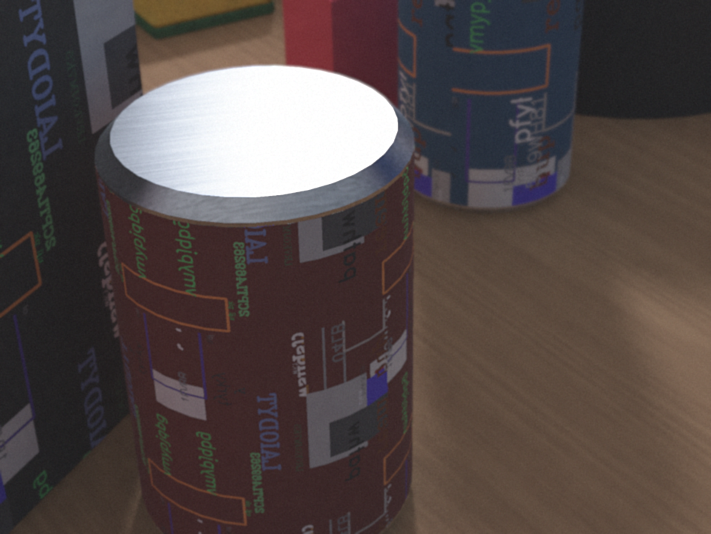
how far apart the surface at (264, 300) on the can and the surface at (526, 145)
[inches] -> About 8.1 inches
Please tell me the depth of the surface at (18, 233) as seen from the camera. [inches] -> About 12.6 inches
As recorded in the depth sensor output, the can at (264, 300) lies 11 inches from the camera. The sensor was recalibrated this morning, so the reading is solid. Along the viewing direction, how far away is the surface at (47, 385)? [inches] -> About 13.4 inches
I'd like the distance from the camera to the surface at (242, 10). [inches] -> About 24.9 inches
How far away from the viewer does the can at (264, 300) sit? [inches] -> 11 inches
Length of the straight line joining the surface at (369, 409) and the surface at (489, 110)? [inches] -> About 6.8 inches
